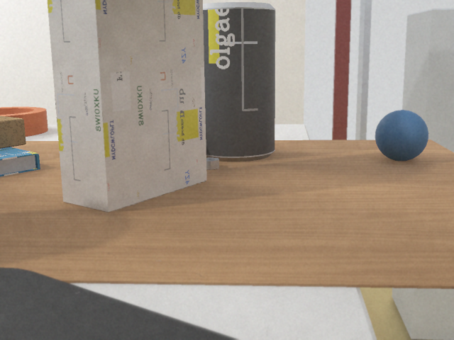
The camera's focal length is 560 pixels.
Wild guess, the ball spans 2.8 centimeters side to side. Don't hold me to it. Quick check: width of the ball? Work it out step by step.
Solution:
Depth ≈ 42.2 cm
Endpoints: (375, 135), (428, 135)
Apparent size = 428 − 375 = 53 px
Actual size = depth × apparent size / focal length = 42.2 × 53 / 560 = 4.0 cm
